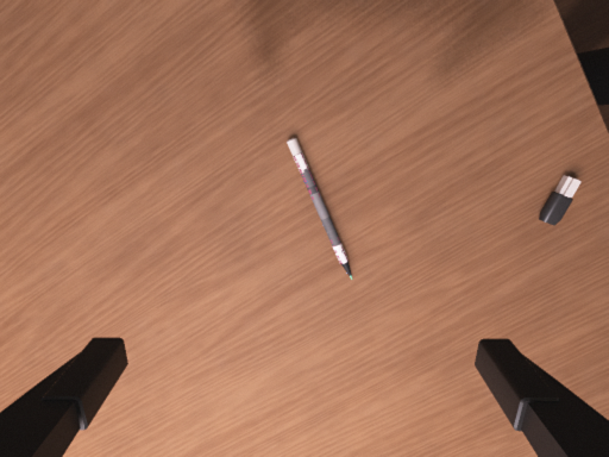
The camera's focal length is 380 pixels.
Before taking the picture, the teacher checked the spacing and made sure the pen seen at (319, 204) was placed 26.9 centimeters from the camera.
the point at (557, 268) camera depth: 28.7 centimeters.
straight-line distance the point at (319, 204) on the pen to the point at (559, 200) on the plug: 16.6 centimeters.
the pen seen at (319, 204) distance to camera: 26.9 centimeters.
